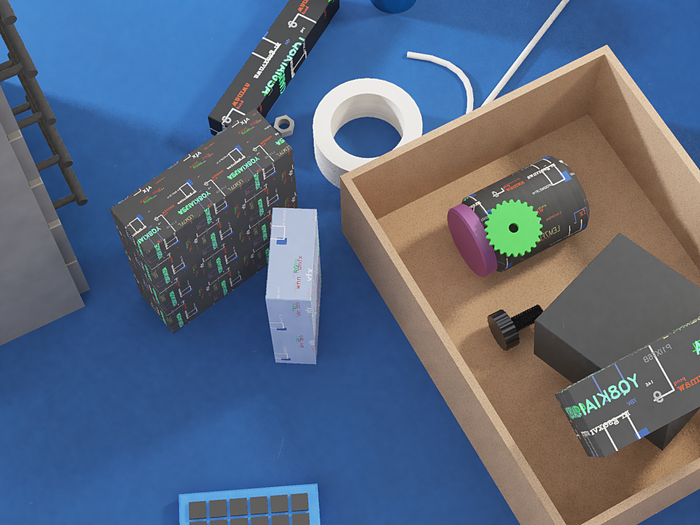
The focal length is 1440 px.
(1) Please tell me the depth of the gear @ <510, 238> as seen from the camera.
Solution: Maybe 1.37 m.
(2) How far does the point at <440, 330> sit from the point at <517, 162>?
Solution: It comes to 0.28 m.
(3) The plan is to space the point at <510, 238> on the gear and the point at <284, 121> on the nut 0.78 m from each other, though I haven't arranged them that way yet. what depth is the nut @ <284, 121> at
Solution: Its depth is about 1.52 m.
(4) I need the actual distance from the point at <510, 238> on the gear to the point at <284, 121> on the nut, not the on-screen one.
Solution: roughly 0.3 m
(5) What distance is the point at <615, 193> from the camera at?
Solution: Roughly 1.48 m from the viewpoint.
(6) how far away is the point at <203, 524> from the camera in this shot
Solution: Approximately 1.33 m.
